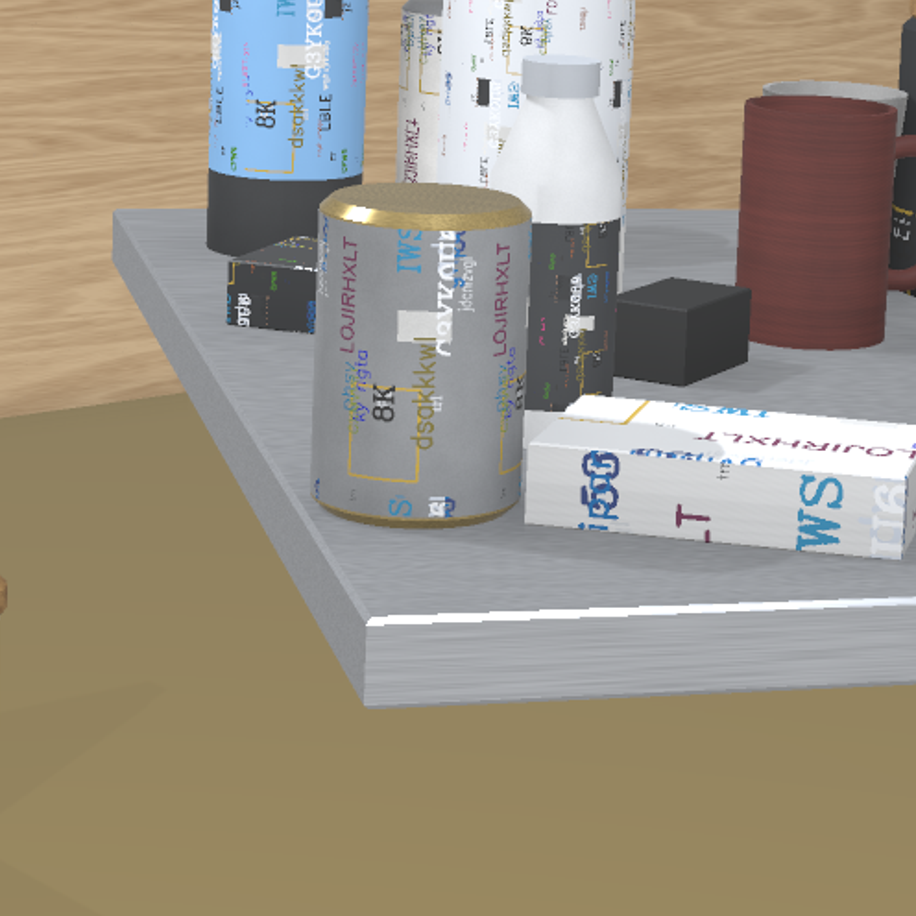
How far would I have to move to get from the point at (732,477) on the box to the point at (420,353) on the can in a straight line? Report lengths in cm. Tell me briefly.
Approximately 11.5cm.
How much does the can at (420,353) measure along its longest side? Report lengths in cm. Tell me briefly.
My estimate is 11.9cm.
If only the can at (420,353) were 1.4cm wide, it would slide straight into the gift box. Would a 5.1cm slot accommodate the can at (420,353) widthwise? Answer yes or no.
no
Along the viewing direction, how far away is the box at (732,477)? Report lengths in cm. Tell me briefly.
Around 112.3cm.
